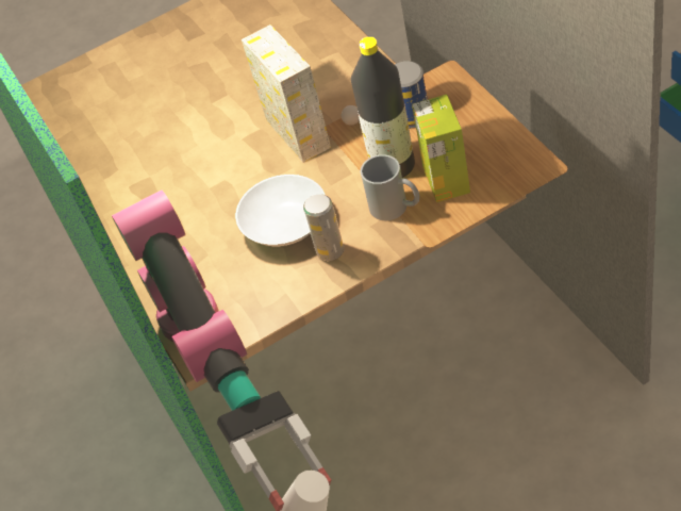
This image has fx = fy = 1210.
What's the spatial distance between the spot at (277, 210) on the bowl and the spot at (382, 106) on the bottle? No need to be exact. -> About 0.3 m.
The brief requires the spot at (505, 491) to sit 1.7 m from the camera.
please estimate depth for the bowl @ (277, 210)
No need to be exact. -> The camera is 2.3 m from the bowl @ (277, 210).
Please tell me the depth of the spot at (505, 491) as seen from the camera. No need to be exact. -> 2.9 m.
